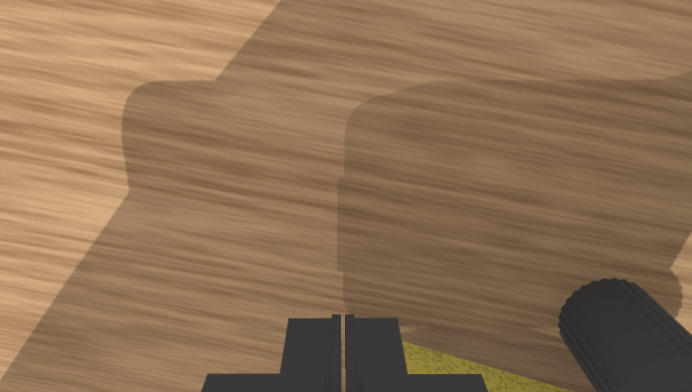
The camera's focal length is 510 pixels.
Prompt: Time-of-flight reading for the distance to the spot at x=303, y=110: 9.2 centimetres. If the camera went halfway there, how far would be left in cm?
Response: 4.6

